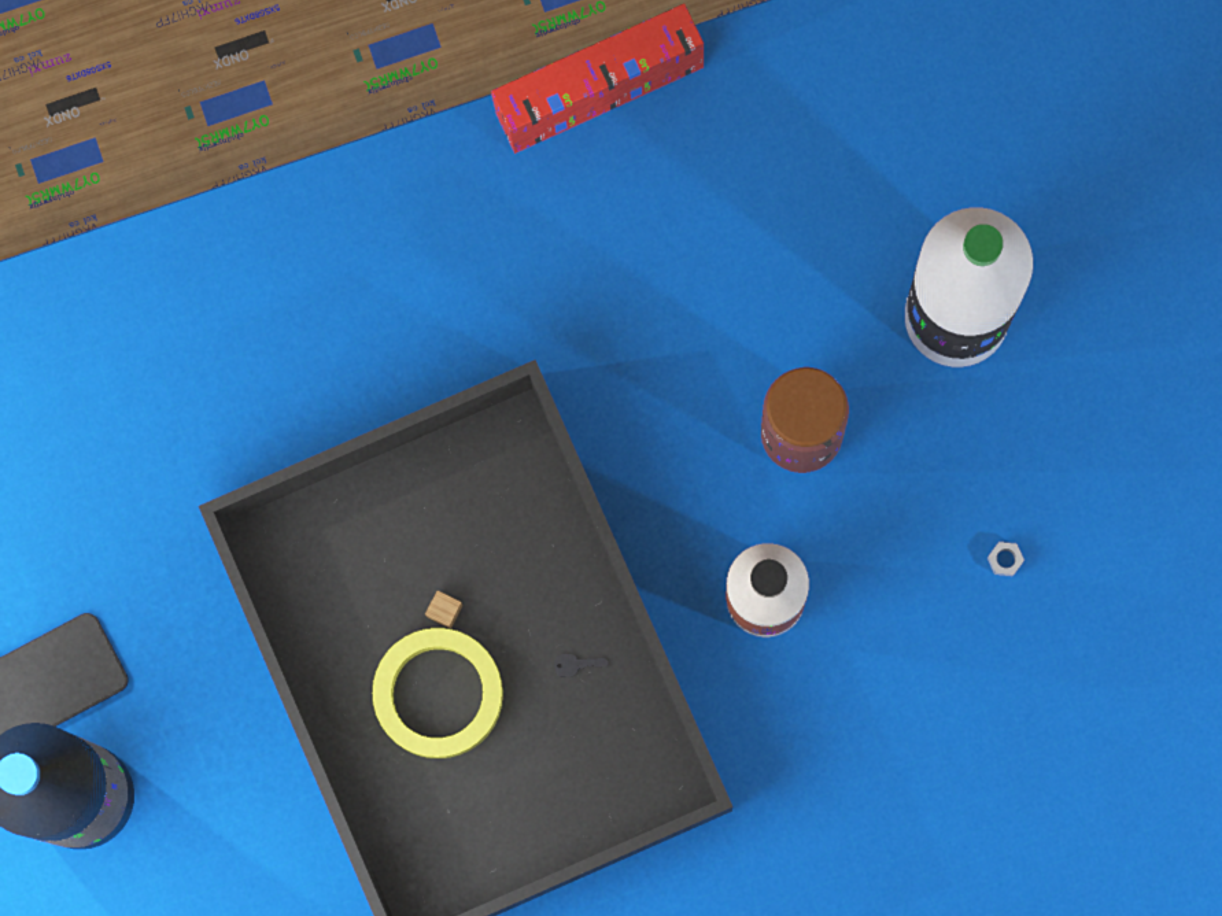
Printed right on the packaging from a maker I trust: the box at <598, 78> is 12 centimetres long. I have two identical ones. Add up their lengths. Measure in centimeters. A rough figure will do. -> 24 centimetres
